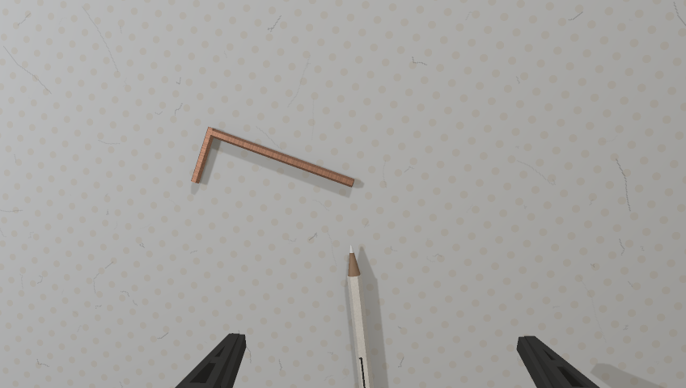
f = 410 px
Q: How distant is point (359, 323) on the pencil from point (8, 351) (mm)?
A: 219 mm.
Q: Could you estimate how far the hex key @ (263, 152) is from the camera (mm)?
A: 226 mm.
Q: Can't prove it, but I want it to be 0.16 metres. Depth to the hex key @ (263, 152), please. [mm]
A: 226 mm.
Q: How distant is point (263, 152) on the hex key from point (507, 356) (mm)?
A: 173 mm.
